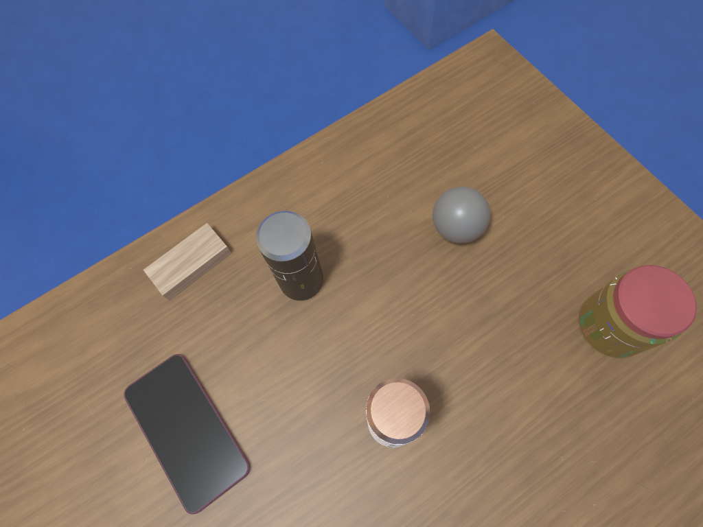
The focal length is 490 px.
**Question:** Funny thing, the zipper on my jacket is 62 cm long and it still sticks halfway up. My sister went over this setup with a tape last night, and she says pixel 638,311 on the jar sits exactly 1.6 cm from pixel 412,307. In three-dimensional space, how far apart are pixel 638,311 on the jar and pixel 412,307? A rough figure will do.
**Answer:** About 23 cm, going by the photo. Is 1.6 cm a typo?

